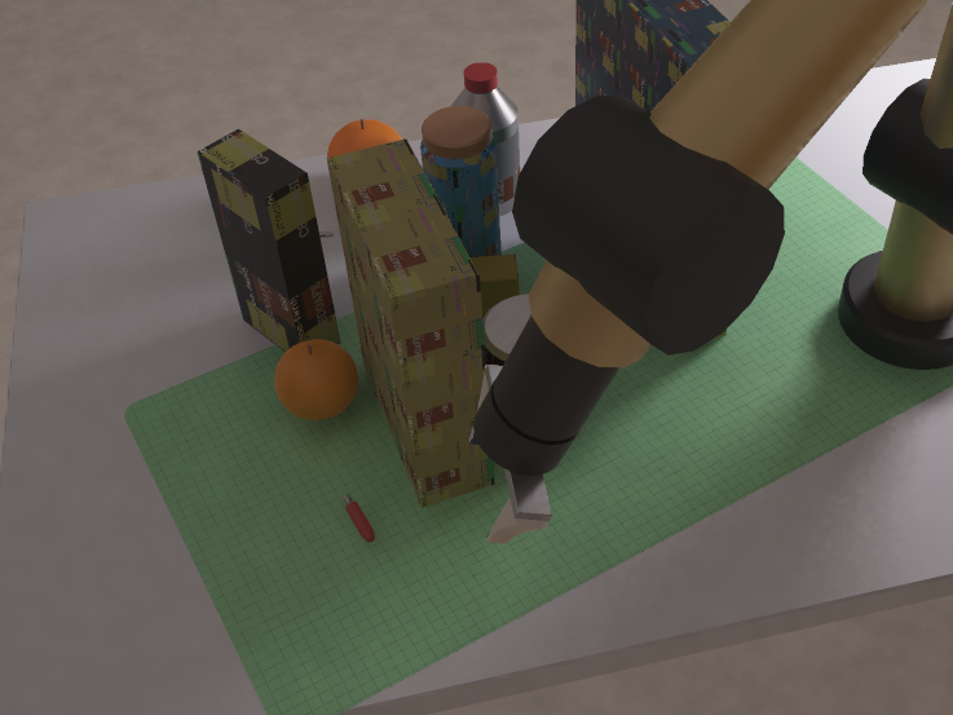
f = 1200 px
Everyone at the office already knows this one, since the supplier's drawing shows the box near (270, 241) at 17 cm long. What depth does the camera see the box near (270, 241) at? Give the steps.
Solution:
Actual span ≈ 17.0 cm, as given
Opposite edges: (243, 132), (301, 341)
Span in pixels = √((301 − 243)² + (341 − 132)²) = 217 px
Distance = focal length × actual span / span in pixels = 1200 × 17.0 / 217 = 94.0 cm
